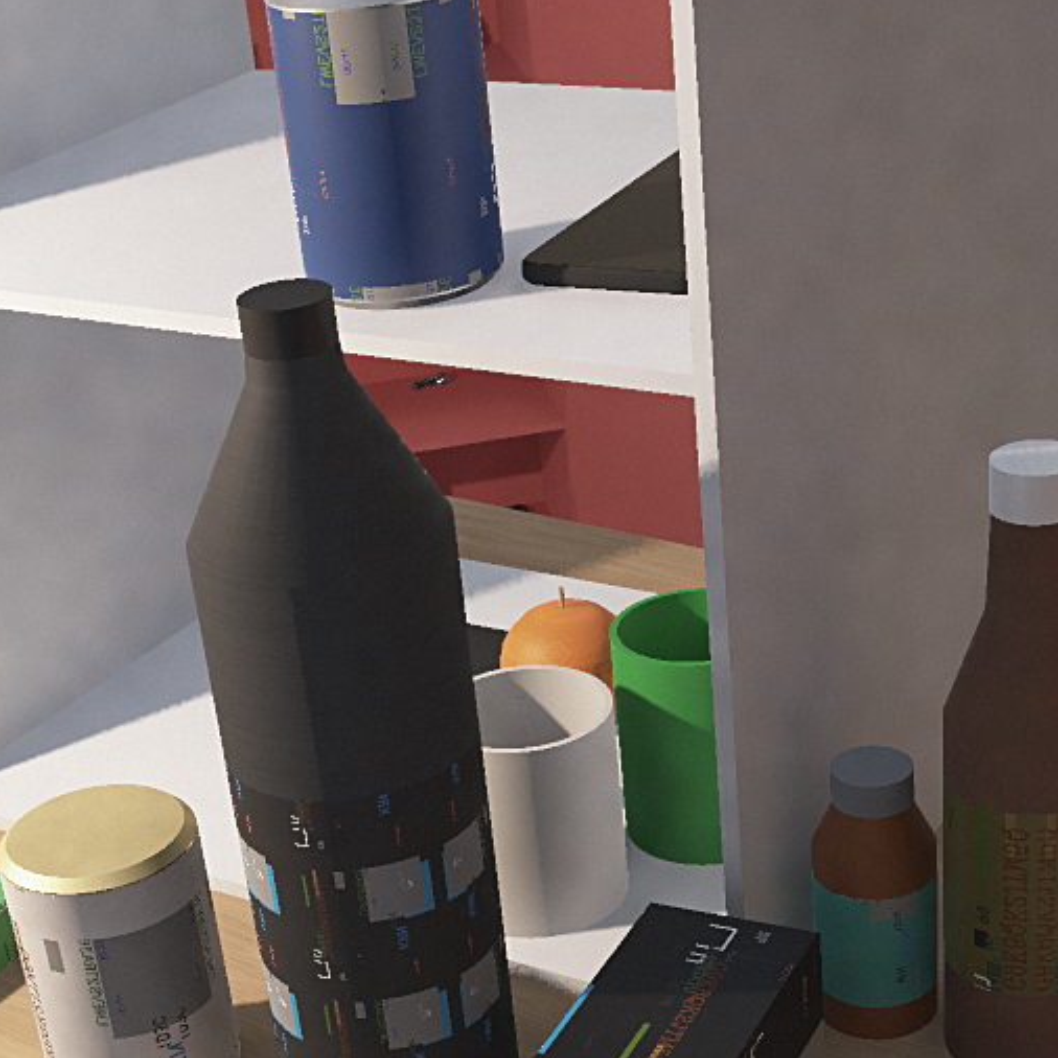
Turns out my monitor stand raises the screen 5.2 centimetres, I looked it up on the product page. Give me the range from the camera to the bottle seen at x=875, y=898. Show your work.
Real size ~ 4.4 cm
Endpoints: (814, 893), (935, 891)
Size in pixels = sqrt((935 - 814)**2 + (893 - 891)**2) = 121 px
Focal length ~ 2350 px
Depth = focal length * real size / size in pixels = 2350 * 4.4 / 121 = 85.5 cm
